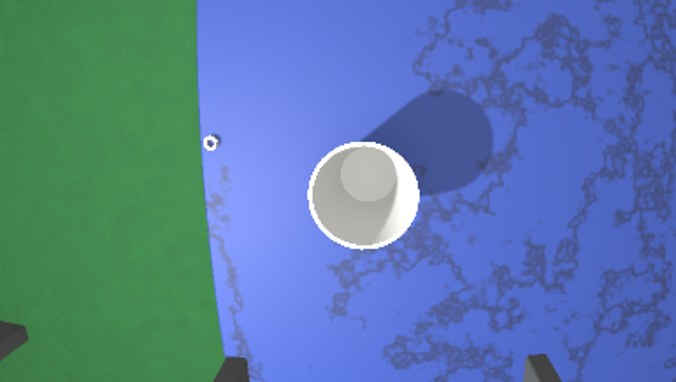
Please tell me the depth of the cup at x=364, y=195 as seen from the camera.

0.488 meters

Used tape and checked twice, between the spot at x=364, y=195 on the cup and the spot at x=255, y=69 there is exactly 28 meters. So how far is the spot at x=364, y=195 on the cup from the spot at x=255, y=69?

Roughly 0.161 meters. The 28 meters figure must have the wrong number or unit.

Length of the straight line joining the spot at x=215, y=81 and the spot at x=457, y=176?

0.254 meters

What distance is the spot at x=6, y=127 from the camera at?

1.26 meters

